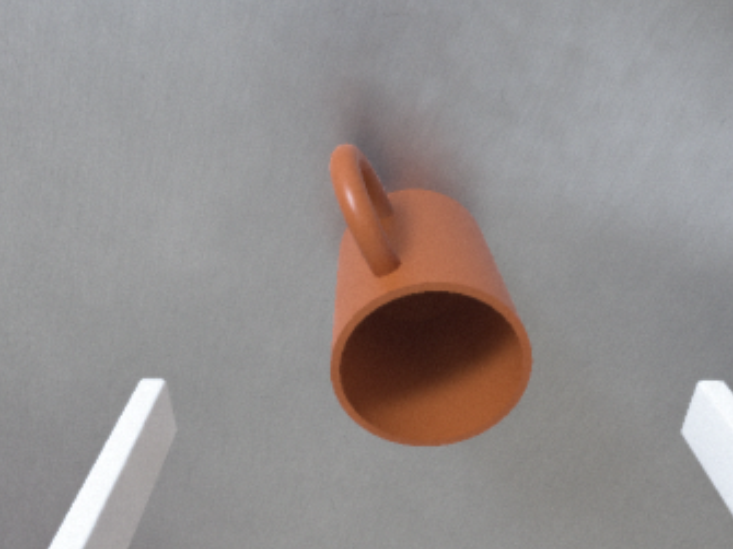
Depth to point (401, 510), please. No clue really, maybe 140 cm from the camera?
34.4 cm

